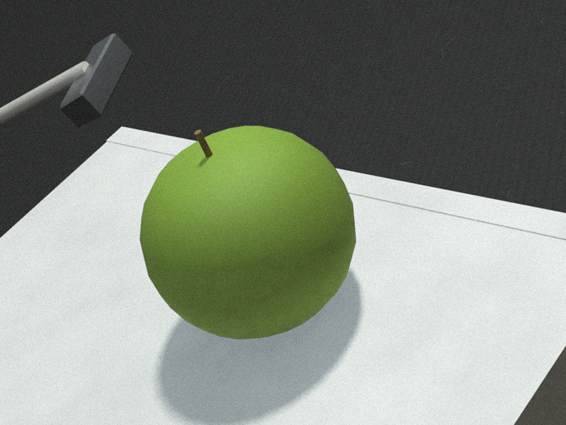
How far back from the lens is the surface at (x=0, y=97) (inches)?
It's 60.9 inches away.
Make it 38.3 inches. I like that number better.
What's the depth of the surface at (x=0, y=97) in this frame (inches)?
Maybe 60.9 inches.
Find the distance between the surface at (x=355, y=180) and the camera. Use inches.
Approximately 17.1 inches.
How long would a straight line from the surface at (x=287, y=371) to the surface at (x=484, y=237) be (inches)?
About 3.5 inches apart.
